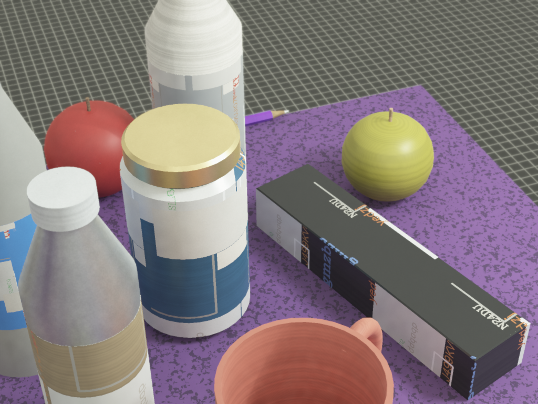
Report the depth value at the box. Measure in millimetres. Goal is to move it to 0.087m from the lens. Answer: 573
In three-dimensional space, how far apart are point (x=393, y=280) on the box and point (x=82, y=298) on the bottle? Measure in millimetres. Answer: 217
